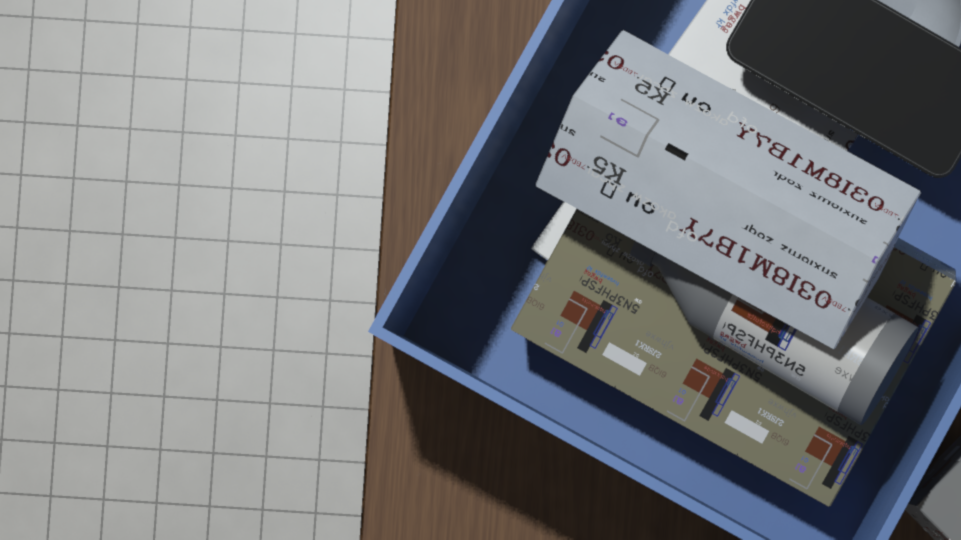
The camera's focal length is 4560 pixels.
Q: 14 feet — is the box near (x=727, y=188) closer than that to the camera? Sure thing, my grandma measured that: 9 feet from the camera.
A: yes
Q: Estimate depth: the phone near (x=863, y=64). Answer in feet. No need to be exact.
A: 9 feet
